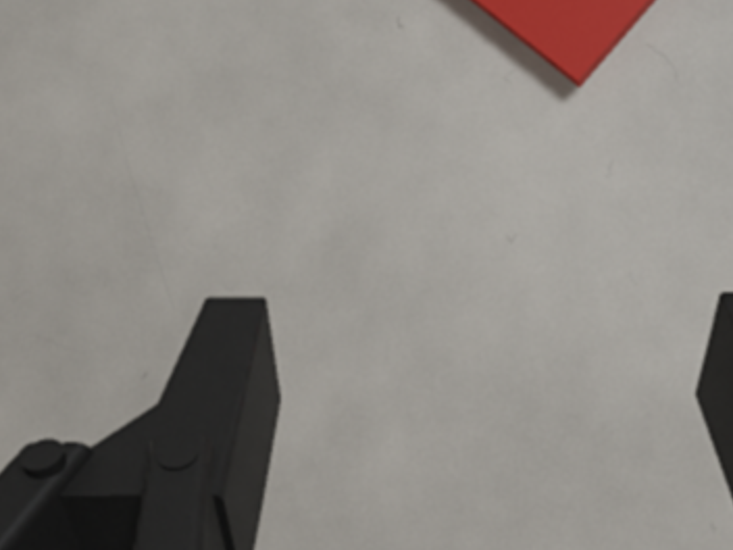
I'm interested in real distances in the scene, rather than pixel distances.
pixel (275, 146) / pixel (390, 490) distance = 4.2 in
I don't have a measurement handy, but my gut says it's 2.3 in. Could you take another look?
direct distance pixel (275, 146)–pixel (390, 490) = 4.2 in
